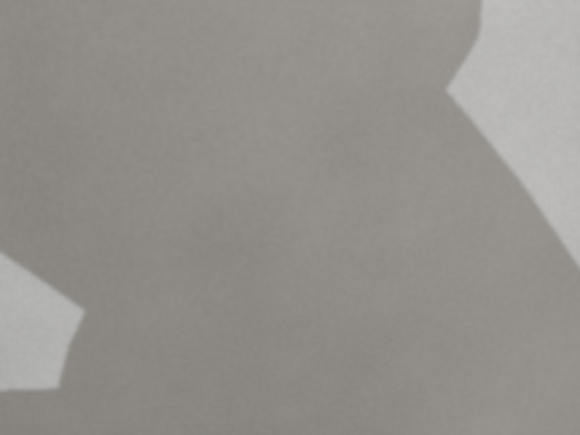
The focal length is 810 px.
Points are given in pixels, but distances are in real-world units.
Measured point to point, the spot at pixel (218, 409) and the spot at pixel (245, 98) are 5.4 cm apart.
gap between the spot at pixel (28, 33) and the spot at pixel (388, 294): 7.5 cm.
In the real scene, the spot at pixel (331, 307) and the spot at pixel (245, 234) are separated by 2.1 cm, point to point.
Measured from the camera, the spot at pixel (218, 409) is 14.6 cm away.
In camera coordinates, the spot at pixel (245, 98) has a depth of 13.2 cm.
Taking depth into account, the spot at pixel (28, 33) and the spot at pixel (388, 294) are 7.5 cm apart.
